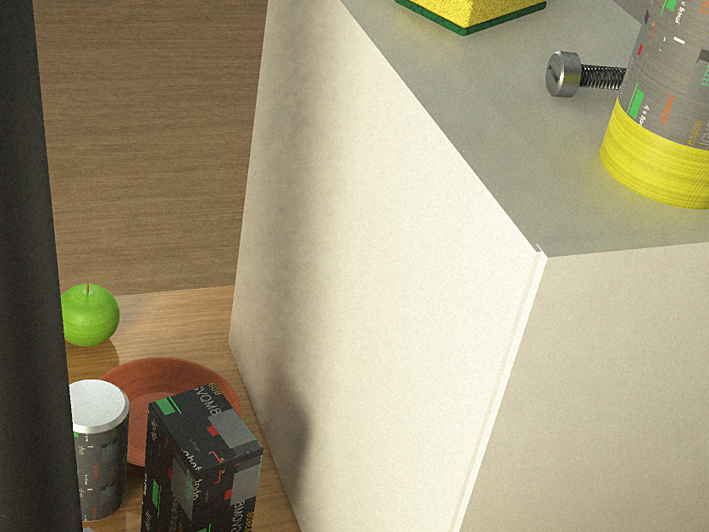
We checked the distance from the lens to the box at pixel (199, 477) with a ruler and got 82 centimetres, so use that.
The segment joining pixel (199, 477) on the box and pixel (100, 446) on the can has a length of 12.4 centimetres.
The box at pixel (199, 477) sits 82 centimetres from the camera.
